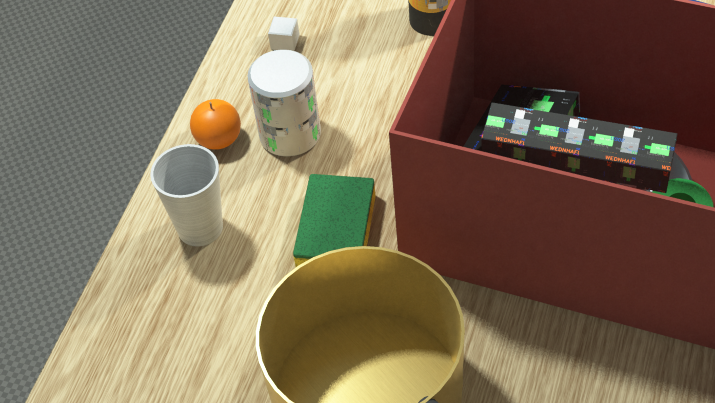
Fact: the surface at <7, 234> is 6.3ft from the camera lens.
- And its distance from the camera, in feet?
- 6.3ft.
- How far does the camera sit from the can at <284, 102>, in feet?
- About 3.6ft.
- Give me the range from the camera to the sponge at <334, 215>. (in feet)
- About 3.6ft.
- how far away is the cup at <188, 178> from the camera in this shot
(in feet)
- About 3.6ft.
